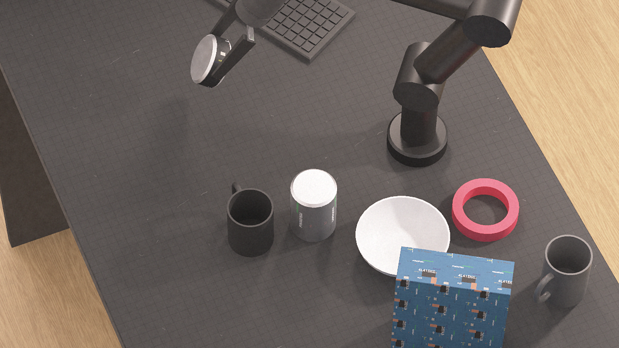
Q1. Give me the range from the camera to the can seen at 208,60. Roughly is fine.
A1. It's 382 cm away.

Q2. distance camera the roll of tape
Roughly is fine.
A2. It's about 382 cm away.

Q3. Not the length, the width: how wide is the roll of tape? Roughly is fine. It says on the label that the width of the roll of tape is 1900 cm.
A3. That 1900 cm doesn't fit this picture. I'd estimate 11 cm.

